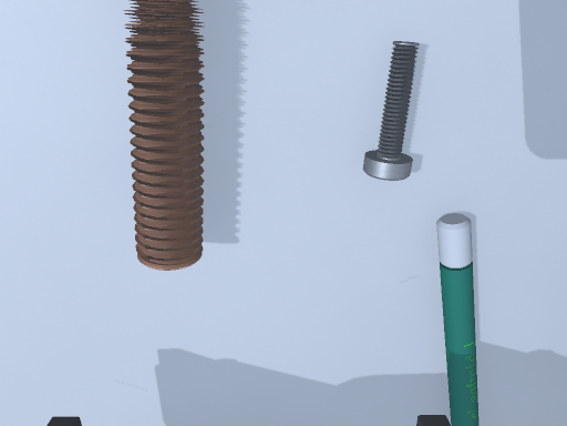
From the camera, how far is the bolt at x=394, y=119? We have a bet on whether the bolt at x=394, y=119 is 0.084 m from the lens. 0.107 m
